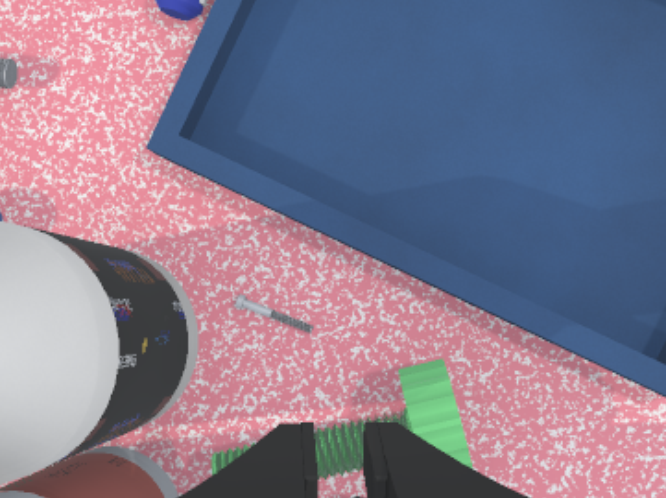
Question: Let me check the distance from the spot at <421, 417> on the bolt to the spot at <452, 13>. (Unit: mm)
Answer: The distance is about 127 millimeters.

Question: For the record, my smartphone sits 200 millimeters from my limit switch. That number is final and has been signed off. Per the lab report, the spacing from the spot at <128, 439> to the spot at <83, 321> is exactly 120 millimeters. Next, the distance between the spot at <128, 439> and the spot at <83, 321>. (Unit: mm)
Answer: 120 millimeters

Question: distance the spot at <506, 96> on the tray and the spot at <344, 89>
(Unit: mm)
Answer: 53 millimeters

